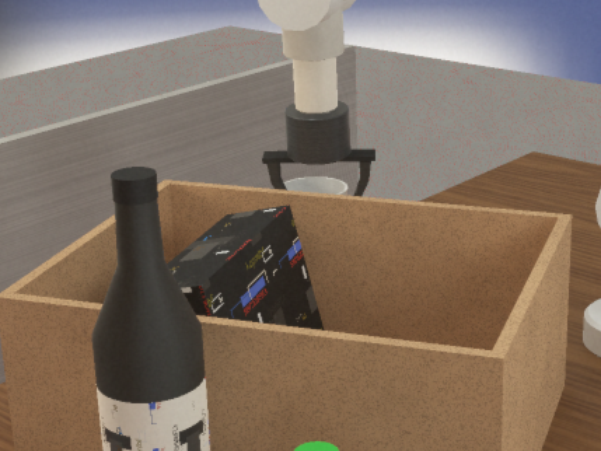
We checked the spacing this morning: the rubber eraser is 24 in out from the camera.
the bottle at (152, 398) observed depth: 34 in
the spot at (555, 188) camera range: 68 in
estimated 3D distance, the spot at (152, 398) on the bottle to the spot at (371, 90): 202 in
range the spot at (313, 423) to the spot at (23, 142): 32 in
